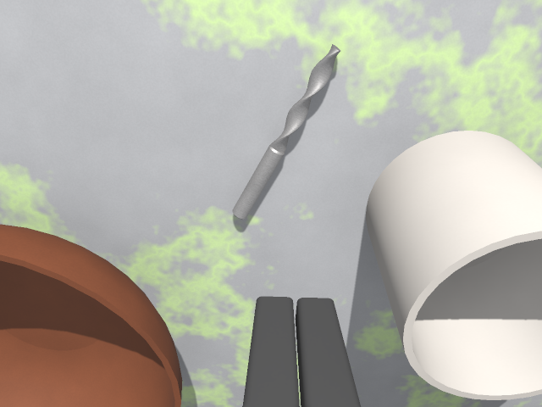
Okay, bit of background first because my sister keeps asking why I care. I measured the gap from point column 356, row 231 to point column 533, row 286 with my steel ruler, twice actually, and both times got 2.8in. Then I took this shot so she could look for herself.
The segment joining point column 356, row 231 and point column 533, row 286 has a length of 2.8in.
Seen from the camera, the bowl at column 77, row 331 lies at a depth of 8.7in.
